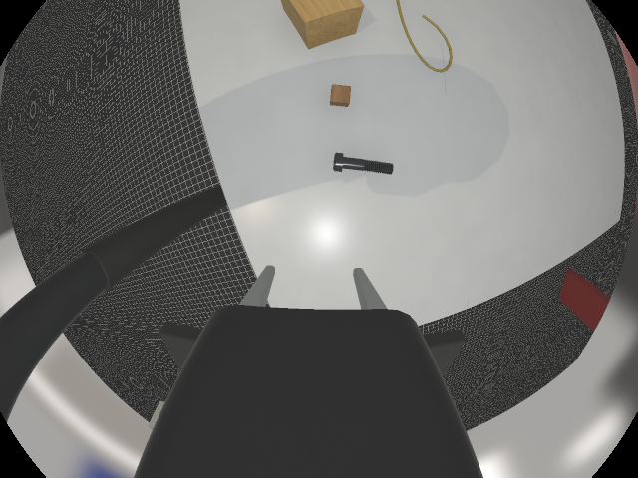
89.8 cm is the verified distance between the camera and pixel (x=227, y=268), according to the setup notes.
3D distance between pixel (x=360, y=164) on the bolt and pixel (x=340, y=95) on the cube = 5.9 cm
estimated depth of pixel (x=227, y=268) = 89.8 cm
